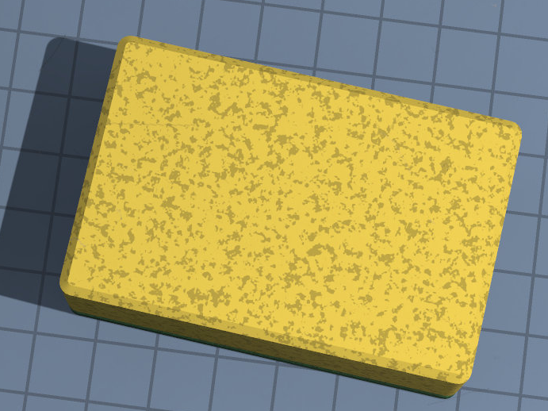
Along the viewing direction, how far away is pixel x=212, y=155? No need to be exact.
The depth is 0.54m.

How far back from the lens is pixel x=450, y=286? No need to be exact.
The depth is 0.54m.

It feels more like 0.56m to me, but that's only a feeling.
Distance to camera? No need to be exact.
About 0.54m.

